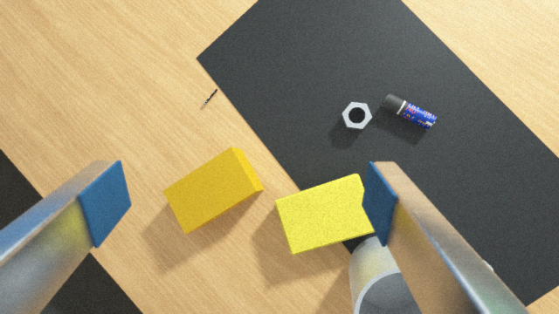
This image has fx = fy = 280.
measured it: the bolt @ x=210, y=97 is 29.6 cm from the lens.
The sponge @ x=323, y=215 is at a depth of 24.7 cm.
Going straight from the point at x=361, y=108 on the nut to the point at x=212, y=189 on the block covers 15.4 cm.
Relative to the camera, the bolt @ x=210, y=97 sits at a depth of 29.6 cm.
